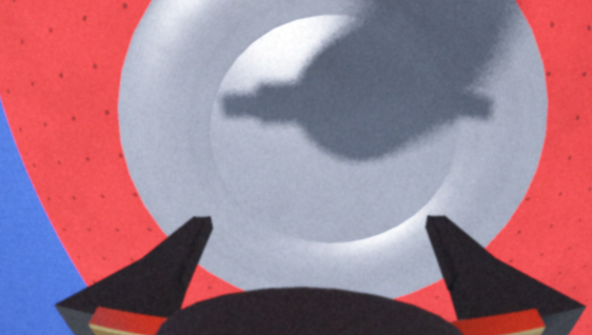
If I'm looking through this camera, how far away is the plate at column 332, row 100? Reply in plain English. I'd estimate 17 cm.
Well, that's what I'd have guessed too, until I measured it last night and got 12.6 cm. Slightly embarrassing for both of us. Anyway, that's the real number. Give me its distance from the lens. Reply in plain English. 12.6 cm from the camera.
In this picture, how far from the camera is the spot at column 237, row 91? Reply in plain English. It's 12.7 cm away.
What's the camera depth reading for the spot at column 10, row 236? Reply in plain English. 102.4 cm from the camera.
